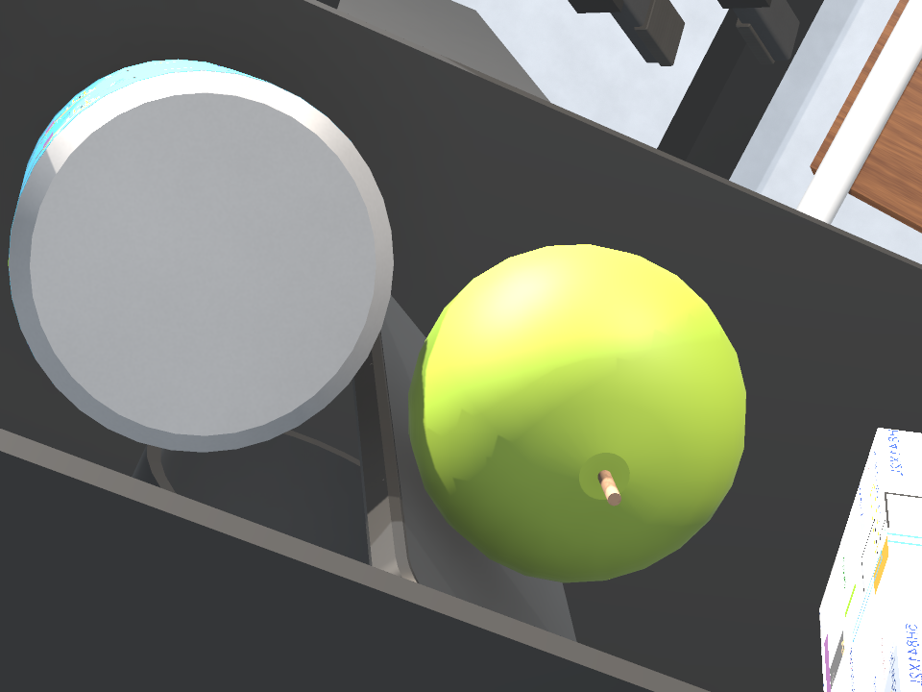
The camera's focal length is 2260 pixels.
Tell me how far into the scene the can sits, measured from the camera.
It's roughly 0.433 meters from the lens.
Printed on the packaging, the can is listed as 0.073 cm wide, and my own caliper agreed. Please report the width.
I think there's been a mix-up: it looks like 0.073 meters, not 0.073 cm.
